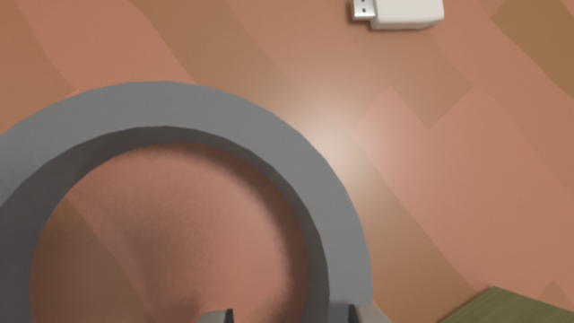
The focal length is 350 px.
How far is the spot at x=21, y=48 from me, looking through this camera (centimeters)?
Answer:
10 centimetres
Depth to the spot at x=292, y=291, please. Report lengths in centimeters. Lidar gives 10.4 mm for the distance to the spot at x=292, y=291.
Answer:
That 10.4 mm doesn't fit this picture. I'd estimate 10.4 centimetres.
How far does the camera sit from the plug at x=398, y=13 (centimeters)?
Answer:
11.2 centimetres
